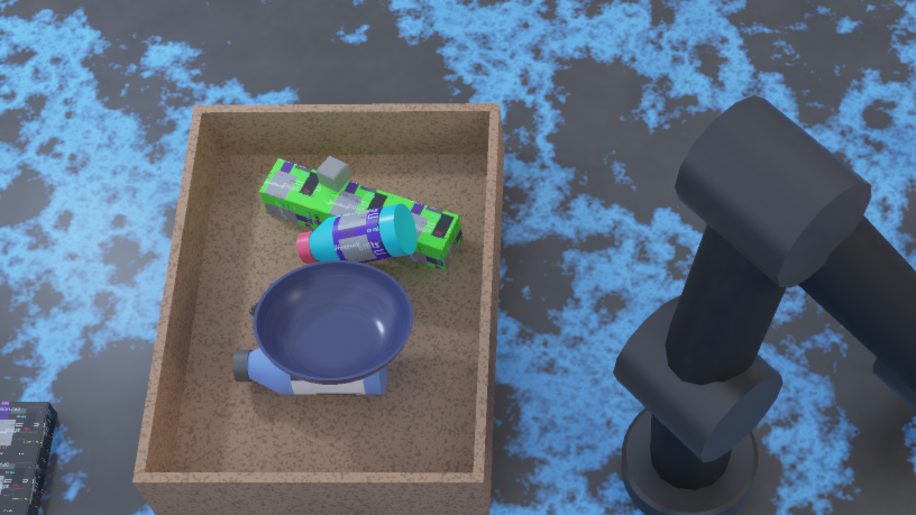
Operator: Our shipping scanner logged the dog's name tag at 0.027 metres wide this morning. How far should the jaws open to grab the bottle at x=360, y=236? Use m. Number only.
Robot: 0.05
